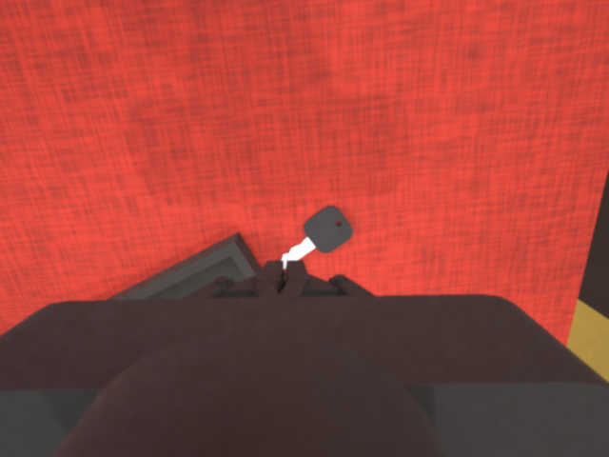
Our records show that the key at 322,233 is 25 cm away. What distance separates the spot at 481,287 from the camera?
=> 27.7 cm
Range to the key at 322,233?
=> 25 cm
